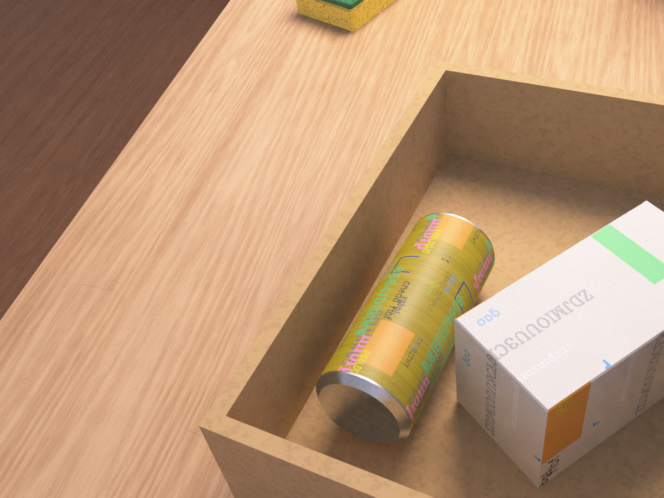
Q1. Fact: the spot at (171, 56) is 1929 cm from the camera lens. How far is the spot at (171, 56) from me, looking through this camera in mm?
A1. About 1929 mm, going by the photo. Is 1929 cm a typo?

